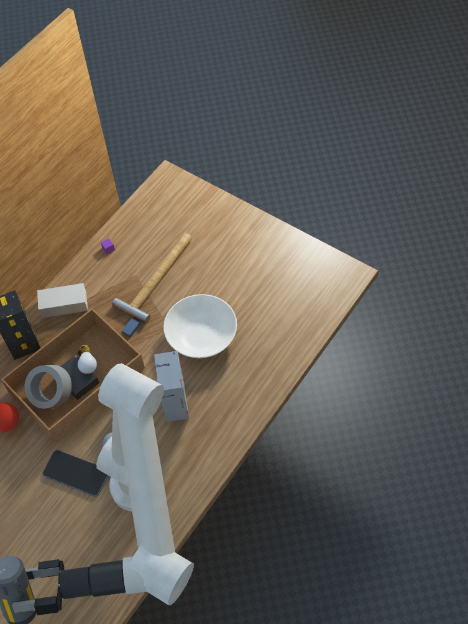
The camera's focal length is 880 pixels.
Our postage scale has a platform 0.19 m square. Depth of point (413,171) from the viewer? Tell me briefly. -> The depth of point (413,171) is 3.44 m.
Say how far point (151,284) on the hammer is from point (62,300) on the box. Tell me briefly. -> The distance from point (151,284) on the hammer to point (62,300) on the box is 0.25 m.
